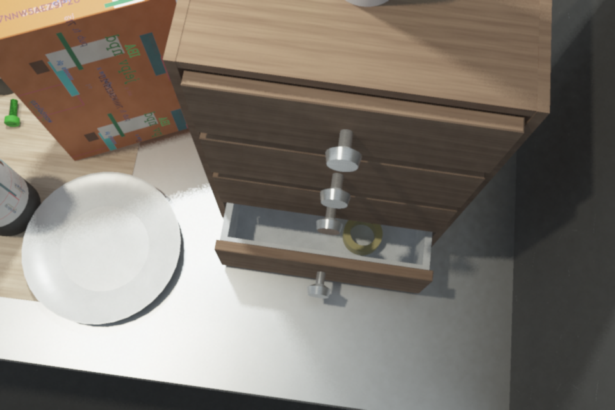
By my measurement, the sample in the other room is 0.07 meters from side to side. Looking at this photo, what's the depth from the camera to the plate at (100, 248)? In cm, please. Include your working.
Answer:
Real size ≈ 19.1 cm
Opposite edges: (43, 304), (158, 190)
Size in pixels = √((158 − 43)² + (304 − 190)²) = 162 px
Focal length ≈ 610 px
Distance from the camera = focal length × real size / size in pixels = 610 × 19.1 / 162 = 71.9 cm
